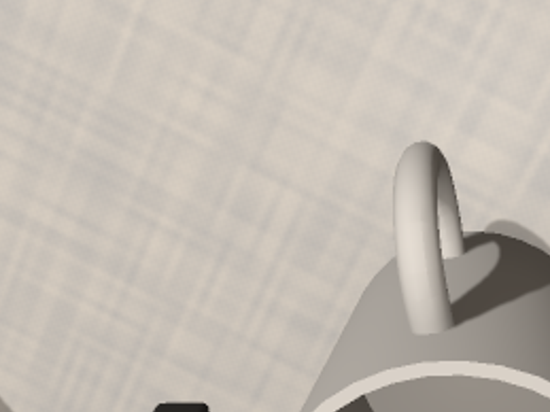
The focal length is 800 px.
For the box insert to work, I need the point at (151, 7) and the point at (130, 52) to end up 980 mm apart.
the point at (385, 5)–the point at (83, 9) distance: 96 mm
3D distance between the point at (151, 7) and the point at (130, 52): 16 mm
